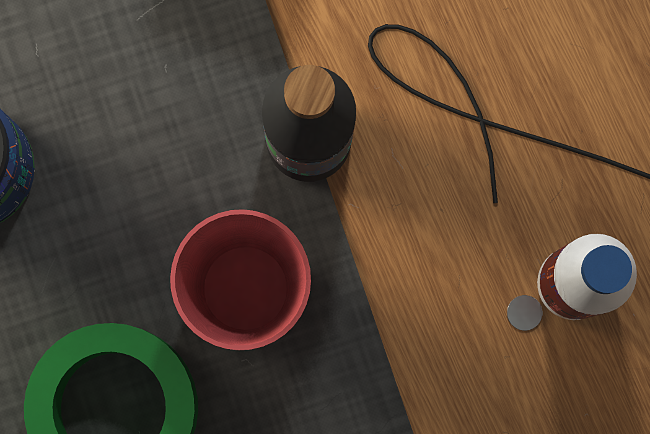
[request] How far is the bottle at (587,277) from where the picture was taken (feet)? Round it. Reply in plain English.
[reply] The distance from the camera to the bottle at (587,277) is 4 feet.
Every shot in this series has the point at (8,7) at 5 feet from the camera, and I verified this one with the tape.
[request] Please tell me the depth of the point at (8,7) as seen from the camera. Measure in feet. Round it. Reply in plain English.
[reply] Along the camera's viewing axis, the point at (8,7) is 5 feet out.
